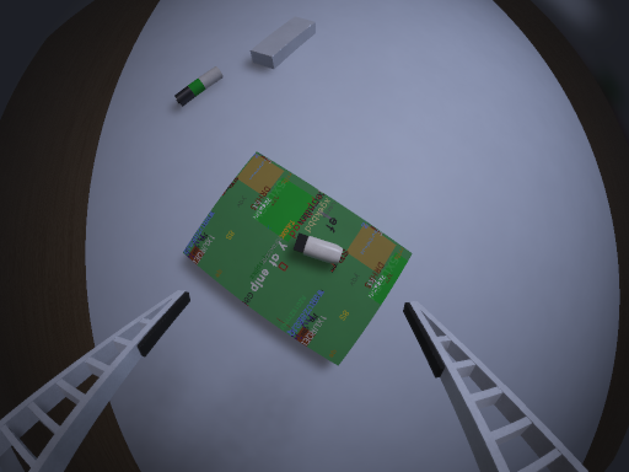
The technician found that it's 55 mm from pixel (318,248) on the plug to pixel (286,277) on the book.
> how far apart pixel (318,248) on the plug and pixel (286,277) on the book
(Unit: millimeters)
55 mm.
